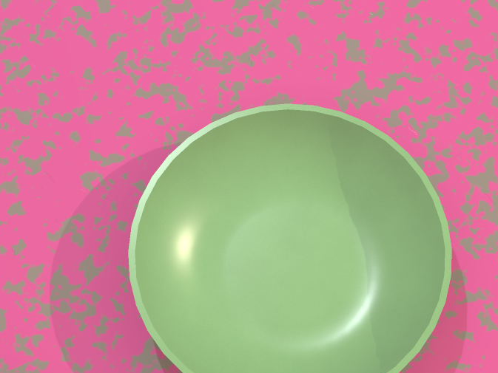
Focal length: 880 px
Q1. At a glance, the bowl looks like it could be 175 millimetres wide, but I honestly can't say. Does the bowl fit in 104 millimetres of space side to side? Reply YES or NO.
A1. NO

